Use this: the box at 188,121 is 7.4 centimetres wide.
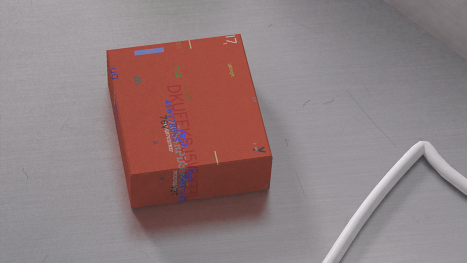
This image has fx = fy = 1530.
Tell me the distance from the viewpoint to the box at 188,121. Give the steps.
Real span ≈ 7.4 cm (given)
Edge pixels: (116, 129), (259, 109)
Span in the image = √((259 - 116)² + (129 - 109)²) = 144 px
Depth = focal length · real span / span in the image = 1530 · 7.4 / 144 = 78.6 cm
